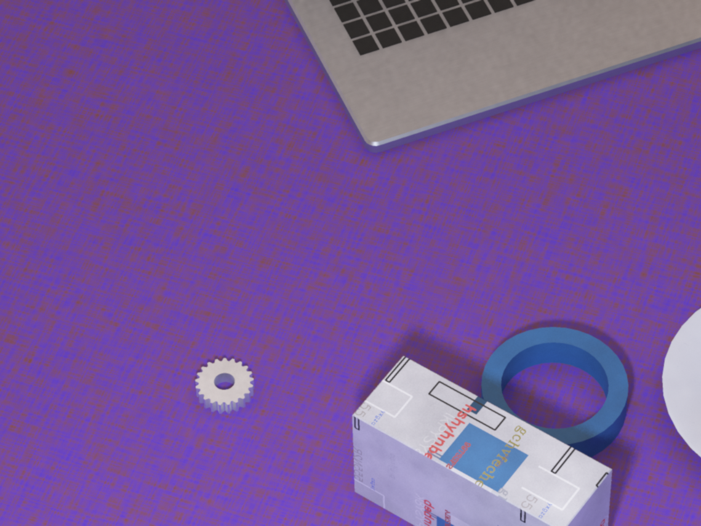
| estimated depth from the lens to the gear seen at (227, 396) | 2.29 metres. |
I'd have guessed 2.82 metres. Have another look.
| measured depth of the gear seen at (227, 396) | 2.29 metres. |
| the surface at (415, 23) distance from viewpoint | 2.51 metres. |
